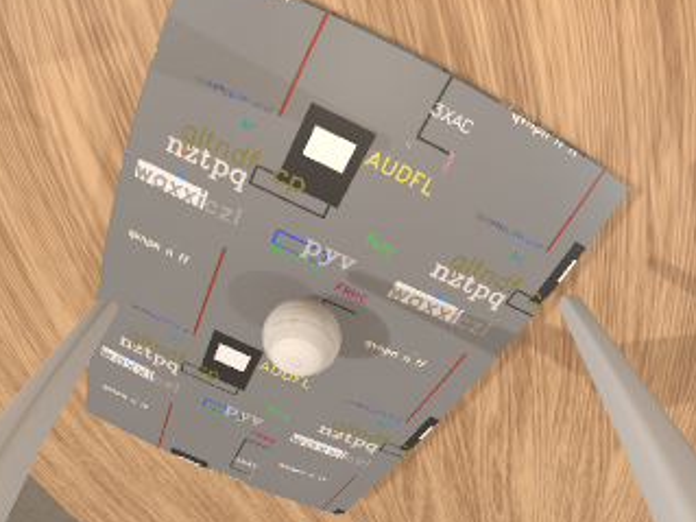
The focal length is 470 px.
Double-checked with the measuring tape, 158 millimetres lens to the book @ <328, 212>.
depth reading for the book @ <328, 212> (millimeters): 158
